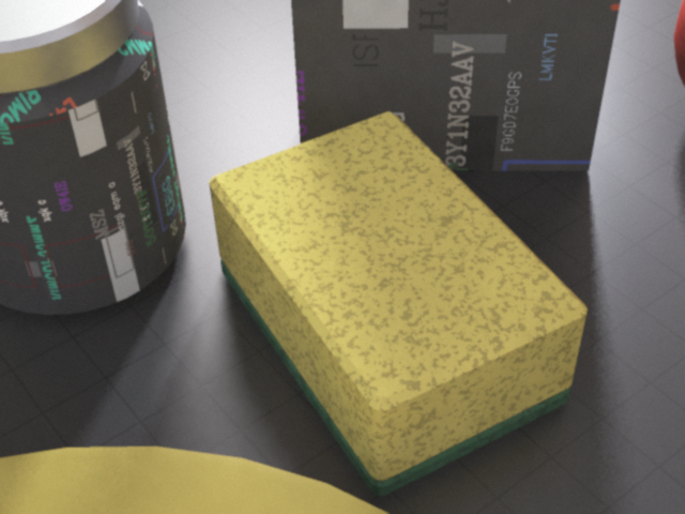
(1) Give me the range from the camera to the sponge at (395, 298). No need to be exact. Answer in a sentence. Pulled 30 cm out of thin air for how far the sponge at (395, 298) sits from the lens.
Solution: The sponge at (395, 298) is at a depth of 27 cm.
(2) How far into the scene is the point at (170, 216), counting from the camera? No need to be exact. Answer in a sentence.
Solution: The point at (170, 216) sits 32 cm from the camera.
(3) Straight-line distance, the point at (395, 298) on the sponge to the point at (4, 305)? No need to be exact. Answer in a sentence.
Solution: Between the point at (395, 298) on the sponge and the point at (4, 305), the distance is 12 cm.
